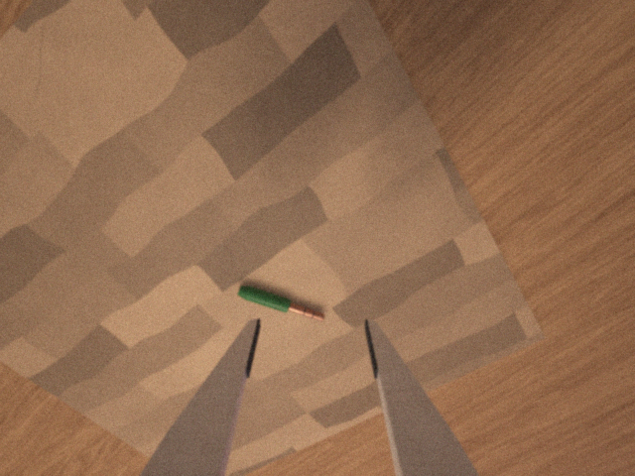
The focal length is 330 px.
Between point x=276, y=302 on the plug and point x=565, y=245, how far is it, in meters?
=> The direct distance between point x=276, y=302 on the plug and point x=565, y=245 works out to 0.219 metres.
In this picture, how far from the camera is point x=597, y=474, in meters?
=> The range from the camera to point x=597, y=474 is 0.368 metres.
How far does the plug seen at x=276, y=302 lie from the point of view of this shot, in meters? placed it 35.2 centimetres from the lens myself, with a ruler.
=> The camera is separated from the plug seen at x=276, y=302 by 0.352 metres.
